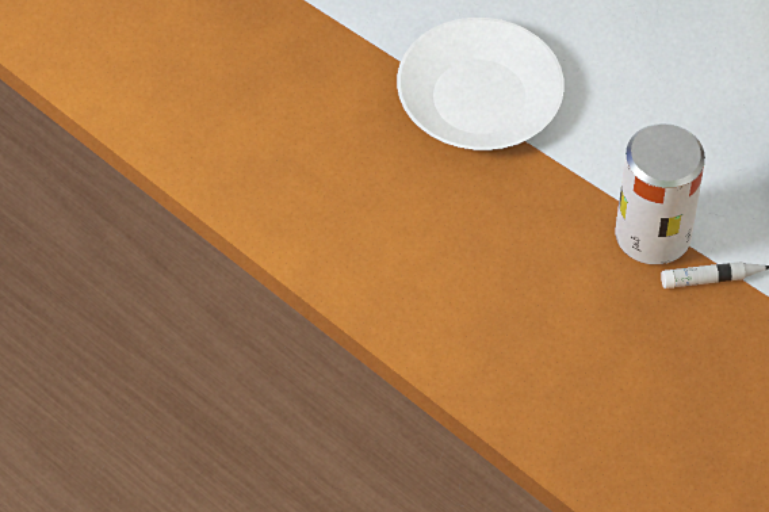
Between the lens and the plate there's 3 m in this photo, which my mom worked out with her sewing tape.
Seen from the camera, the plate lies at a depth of 3 m.
